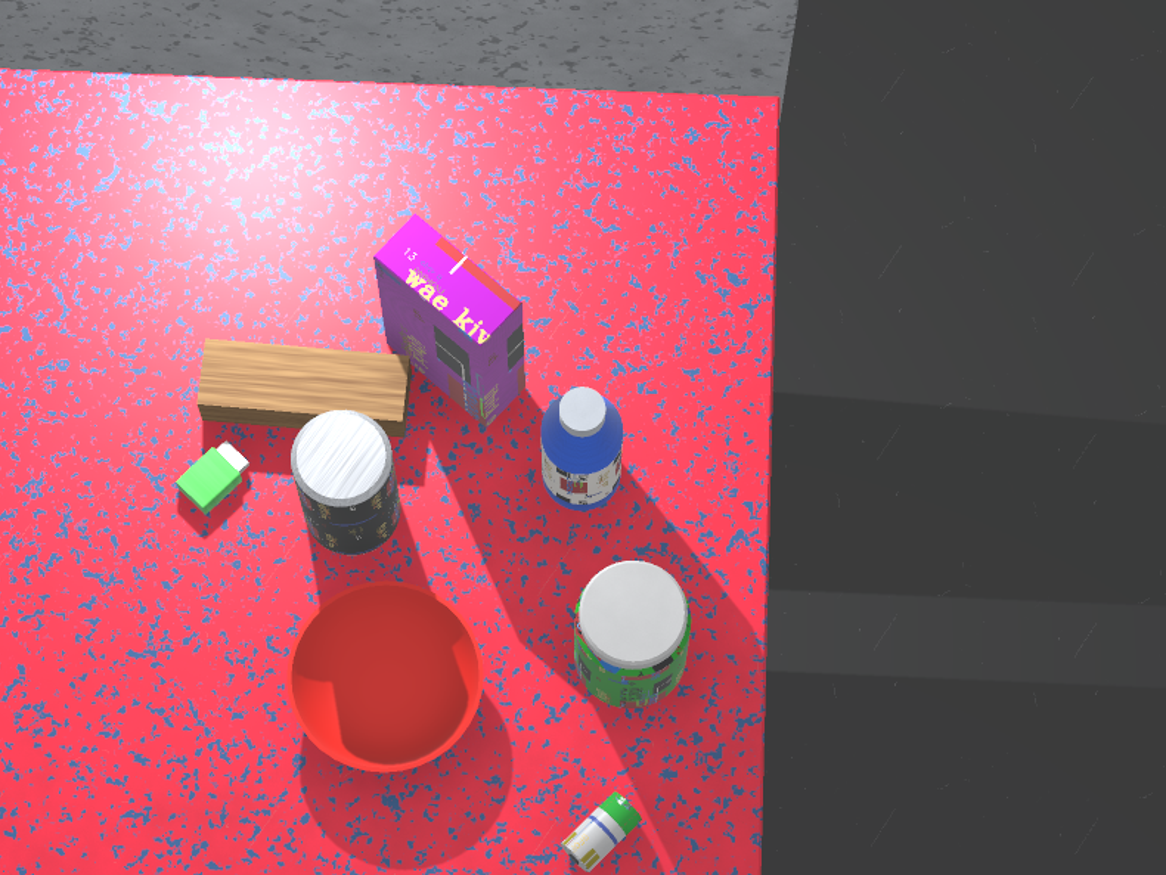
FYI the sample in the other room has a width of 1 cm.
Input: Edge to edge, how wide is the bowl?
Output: Approximately 13 cm.
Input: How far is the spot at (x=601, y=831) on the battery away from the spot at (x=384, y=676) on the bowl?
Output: Approximately 18 cm.
